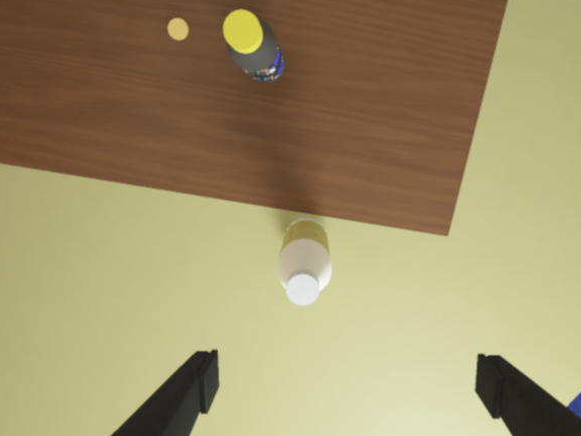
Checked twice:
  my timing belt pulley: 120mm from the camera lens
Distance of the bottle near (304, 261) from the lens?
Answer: 346mm
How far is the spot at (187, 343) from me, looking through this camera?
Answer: 527mm
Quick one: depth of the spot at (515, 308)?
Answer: 483mm
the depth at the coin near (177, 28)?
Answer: 423mm
